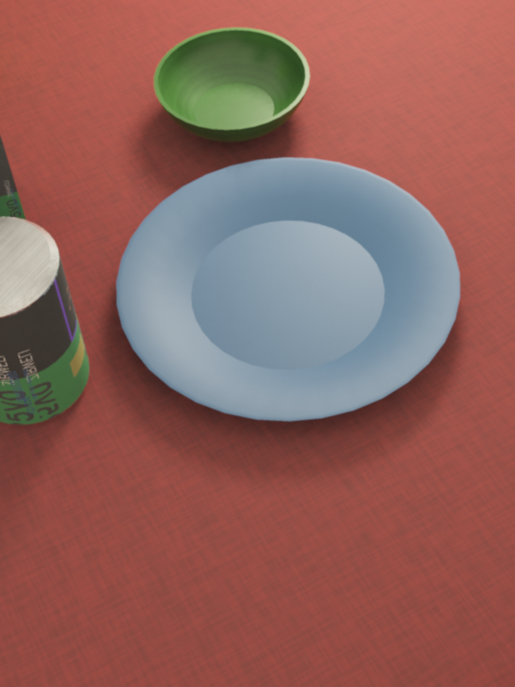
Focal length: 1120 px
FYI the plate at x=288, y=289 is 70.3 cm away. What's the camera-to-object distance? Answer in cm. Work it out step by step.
Depth ≈ 70.3 cm (given)
So the depth is 70.3 cm.
